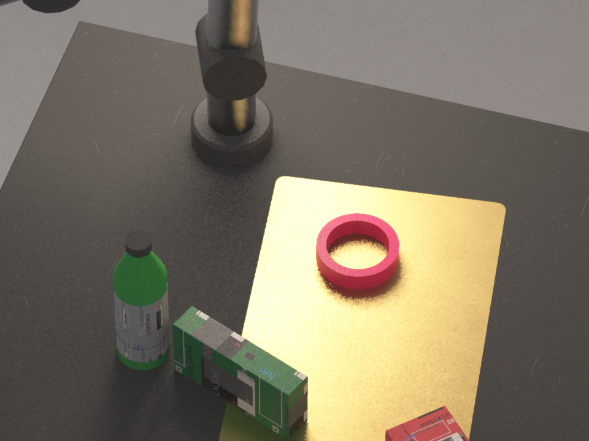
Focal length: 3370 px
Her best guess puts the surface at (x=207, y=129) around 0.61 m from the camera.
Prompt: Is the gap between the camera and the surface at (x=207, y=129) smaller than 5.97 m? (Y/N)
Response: Y

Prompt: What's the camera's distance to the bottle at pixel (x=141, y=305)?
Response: 3.85 m

